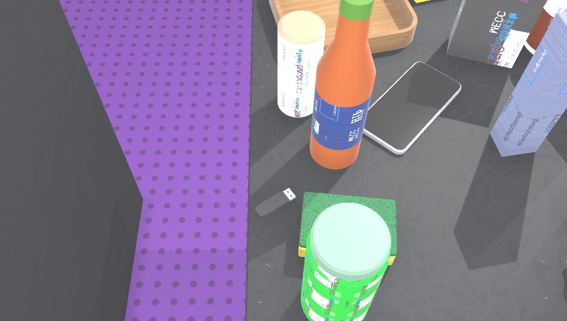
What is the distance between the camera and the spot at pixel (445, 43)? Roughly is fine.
Maybe 75 centimeters.
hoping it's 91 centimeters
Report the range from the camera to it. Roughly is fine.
It's 75 centimeters away.
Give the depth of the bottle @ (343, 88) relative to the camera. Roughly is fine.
About 51 centimeters from the camera.
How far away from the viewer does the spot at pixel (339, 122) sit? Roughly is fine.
It's roughly 55 centimeters from the lens.
